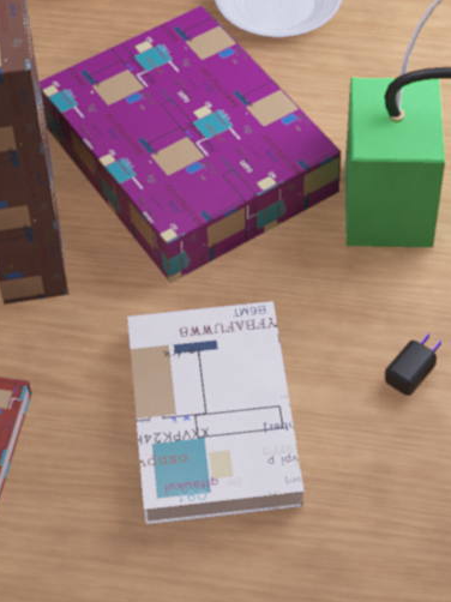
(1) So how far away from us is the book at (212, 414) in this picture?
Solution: 1.31 m
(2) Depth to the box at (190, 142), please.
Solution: 1.45 m
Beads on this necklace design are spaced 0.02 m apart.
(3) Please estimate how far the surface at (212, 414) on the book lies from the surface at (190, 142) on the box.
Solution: 0.29 m
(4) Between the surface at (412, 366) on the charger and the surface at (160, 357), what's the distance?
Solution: 0.22 m
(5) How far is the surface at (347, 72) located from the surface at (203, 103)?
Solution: 0.19 m
